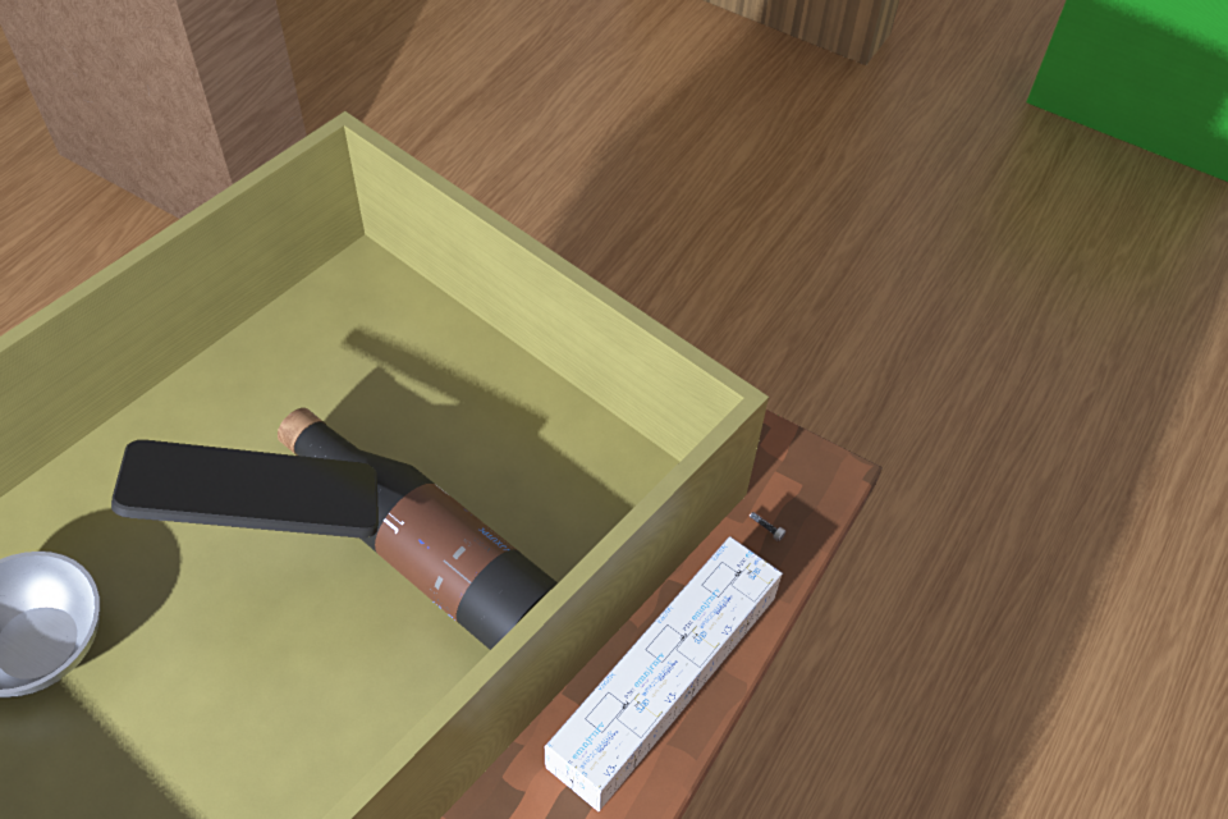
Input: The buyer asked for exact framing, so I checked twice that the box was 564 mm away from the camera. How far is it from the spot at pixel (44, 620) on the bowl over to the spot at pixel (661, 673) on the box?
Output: approx. 304 mm
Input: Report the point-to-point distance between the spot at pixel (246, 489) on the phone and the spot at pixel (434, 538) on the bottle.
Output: approx. 90 mm
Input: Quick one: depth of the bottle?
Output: approx. 582 mm
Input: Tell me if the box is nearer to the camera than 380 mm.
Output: nope
